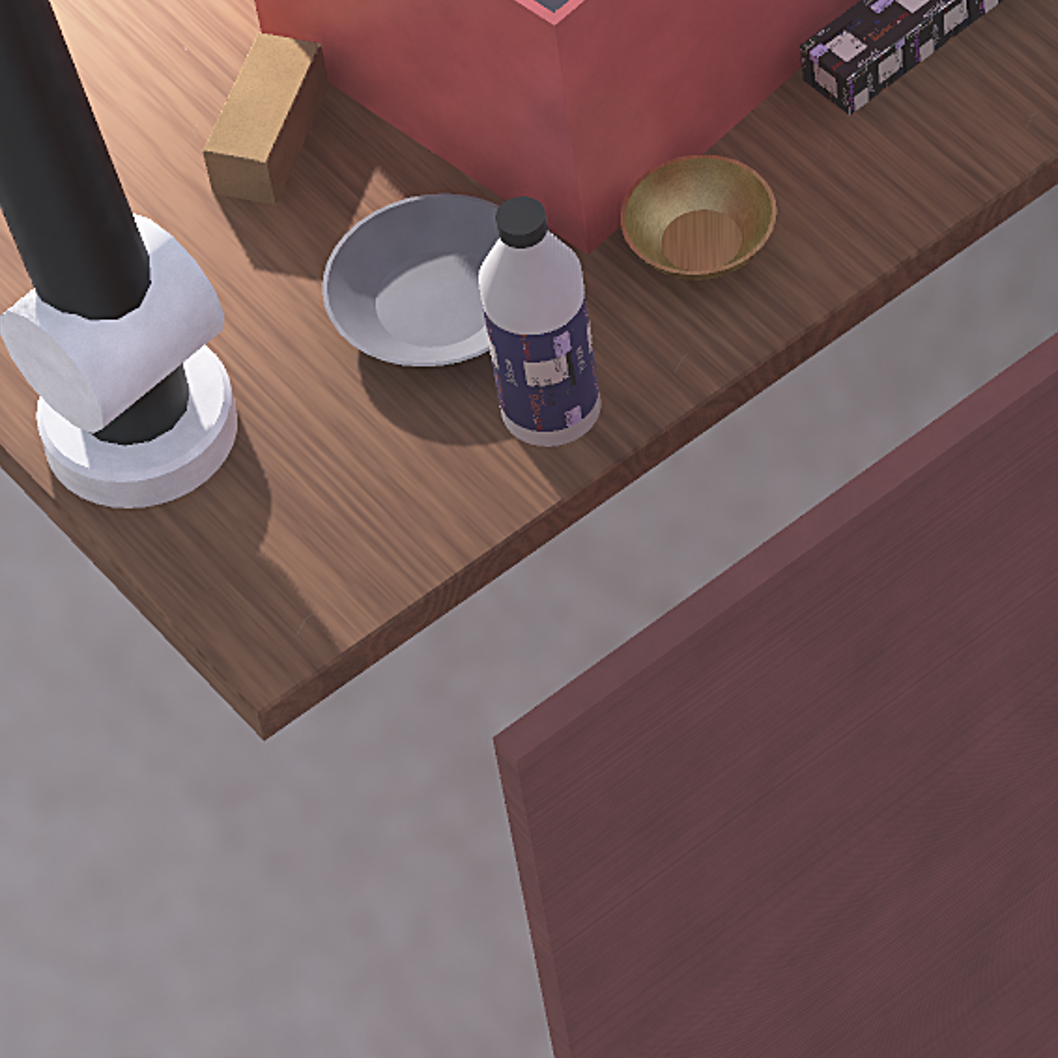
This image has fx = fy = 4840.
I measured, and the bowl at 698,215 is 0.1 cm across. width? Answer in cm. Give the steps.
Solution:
0.1 cm can't be right, so I'll go by the picture.
Distance ≈ 311.1 cm
Edges: (621, 217), (774, 217)
Size in the image = 774 − 621 = 153 px
True size = distance × size in the image ÷ focal length = 311.1 × 153 ÷ 4840 = 9.8 cm
